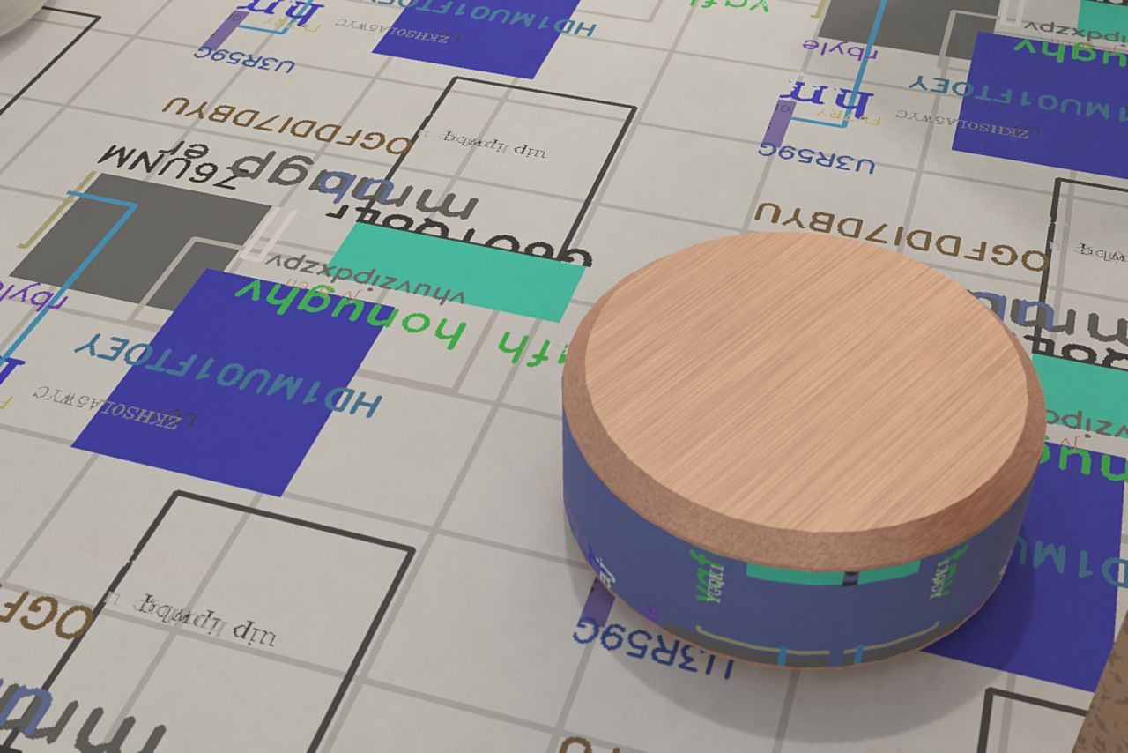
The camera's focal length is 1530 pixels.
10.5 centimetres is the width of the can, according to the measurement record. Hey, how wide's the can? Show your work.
Actual size ≈ 10.5 cm, as given
No estimate is needed, so the answer is 10.5 cm.
